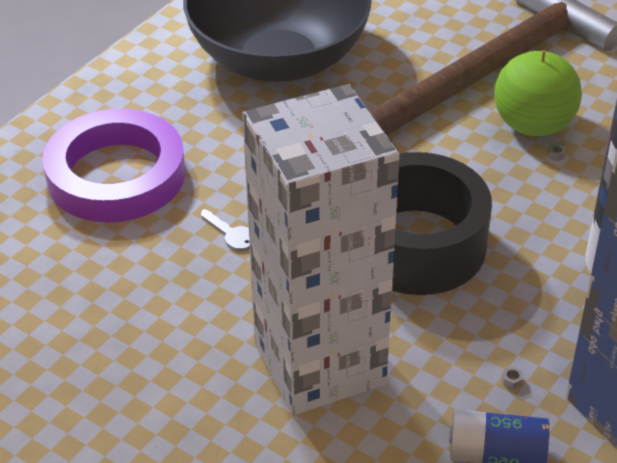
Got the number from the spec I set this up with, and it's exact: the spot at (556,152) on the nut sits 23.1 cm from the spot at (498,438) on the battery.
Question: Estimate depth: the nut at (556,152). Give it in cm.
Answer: 77.5

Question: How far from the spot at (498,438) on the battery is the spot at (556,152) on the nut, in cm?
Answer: 23.1

